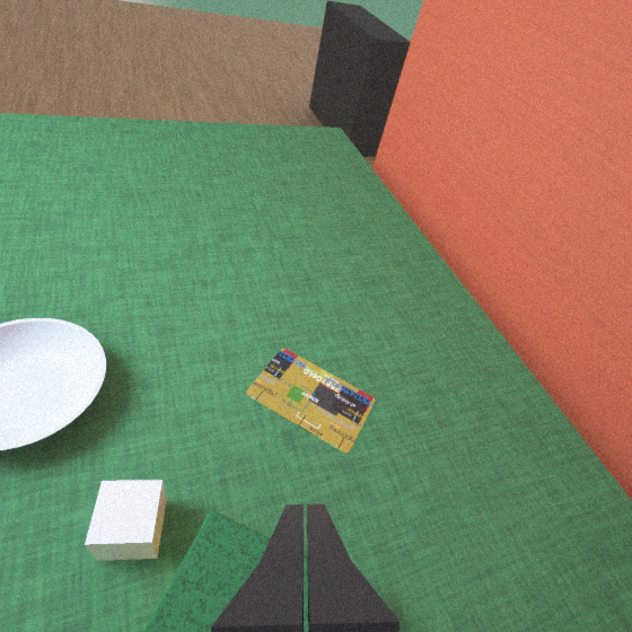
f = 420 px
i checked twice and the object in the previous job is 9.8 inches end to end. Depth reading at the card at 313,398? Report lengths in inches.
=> 12.4 inches
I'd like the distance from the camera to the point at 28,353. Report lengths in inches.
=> 11.5 inches
